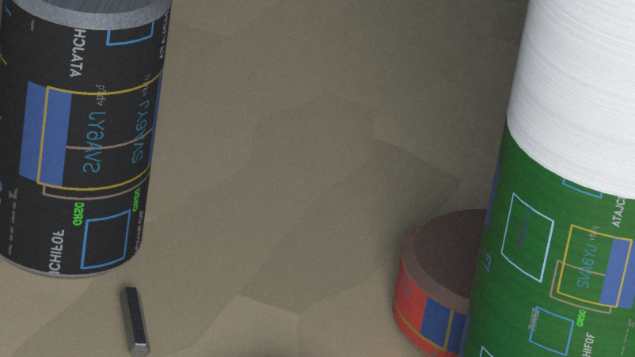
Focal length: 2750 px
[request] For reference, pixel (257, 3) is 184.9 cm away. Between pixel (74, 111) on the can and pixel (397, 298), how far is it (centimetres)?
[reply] 20.8
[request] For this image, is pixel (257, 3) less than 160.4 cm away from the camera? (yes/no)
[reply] no
